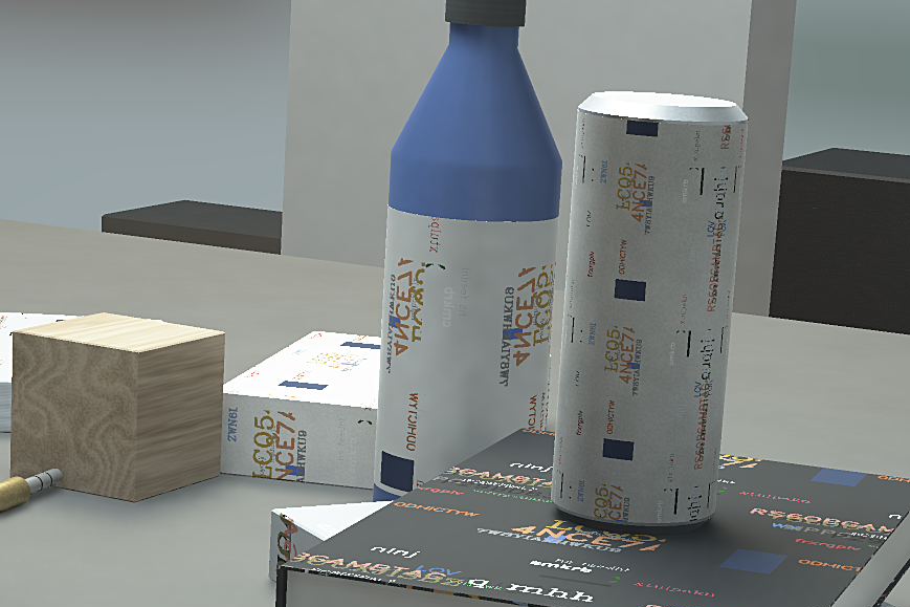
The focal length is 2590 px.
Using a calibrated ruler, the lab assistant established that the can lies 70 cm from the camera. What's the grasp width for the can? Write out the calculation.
Distance from the camera = 70.0 cm (from the question)
Endpoints: (563, 308), (729, 319)
Size in the image = √((729 - 563)² + (319 - 308)²) = 166 px
Real size = distance from the camera × size in the image / focal length = 70.0 × 166 / 2590 = 4.5 cm
